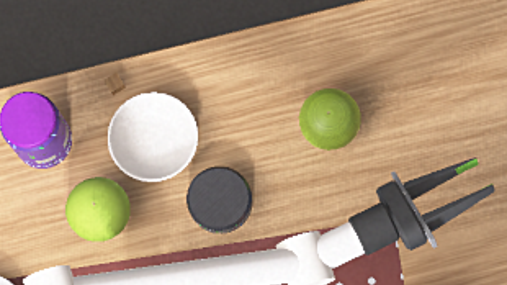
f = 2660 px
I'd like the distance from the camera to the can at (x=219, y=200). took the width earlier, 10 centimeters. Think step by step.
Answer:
True size = 10.0 cm (as stated)
Endpoints: (196, 176), (243, 224)
Apparent size = sqrt((243 - 196)^2 + (224 - 176)^2) = 67 px
Depth = focal length * true size / apparent size = 2660 * 10.0 / 67 = 397.0 cm
